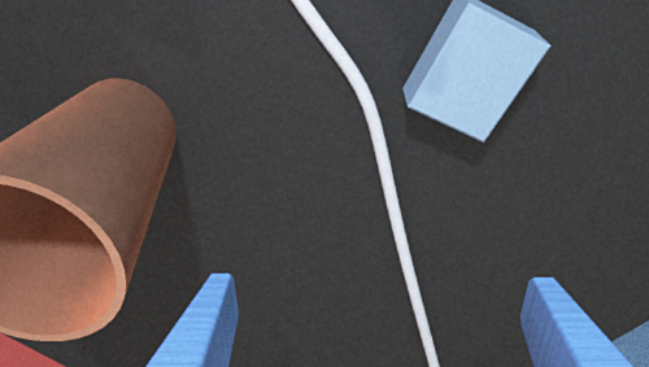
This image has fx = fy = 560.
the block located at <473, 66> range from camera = 0.224 m
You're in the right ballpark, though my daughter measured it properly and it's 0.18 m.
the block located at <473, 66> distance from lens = 0.18 m
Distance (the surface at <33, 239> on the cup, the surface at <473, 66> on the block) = 0.15 m
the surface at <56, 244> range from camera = 0.18 m
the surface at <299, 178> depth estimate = 0.224 m
